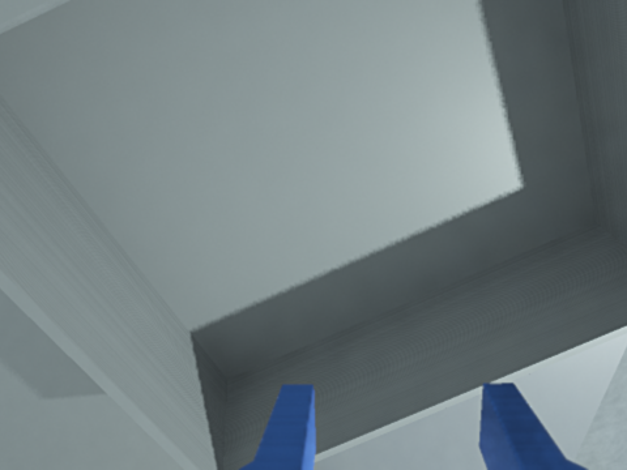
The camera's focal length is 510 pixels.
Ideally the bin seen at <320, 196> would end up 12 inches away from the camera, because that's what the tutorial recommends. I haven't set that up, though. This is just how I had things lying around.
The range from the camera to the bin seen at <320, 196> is 11.5 inches.
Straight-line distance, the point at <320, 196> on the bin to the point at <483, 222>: 4.1 inches.
